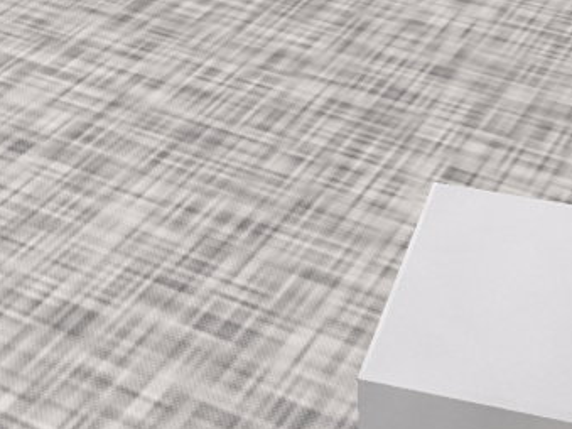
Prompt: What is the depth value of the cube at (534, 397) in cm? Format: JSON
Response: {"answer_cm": 17}

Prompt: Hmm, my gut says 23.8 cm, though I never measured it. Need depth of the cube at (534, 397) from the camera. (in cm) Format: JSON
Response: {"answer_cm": 17}

